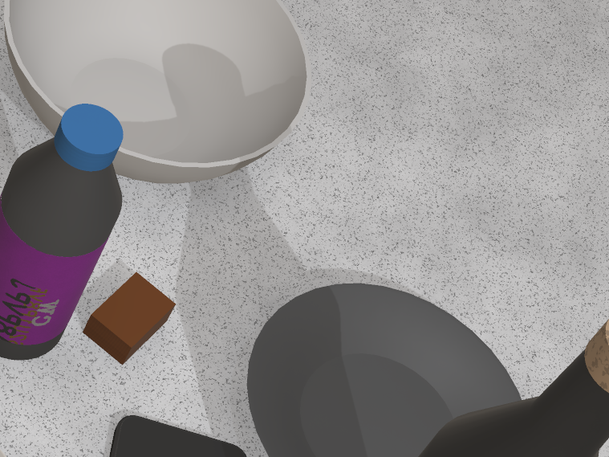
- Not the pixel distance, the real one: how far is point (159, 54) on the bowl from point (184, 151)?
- About 7.3 centimeters
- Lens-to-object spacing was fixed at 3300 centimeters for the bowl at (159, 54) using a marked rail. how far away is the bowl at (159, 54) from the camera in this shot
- 3300 centimeters can't be right. It looks like about 113.4 centimeters.
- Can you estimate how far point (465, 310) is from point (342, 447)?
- About 14 centimeters
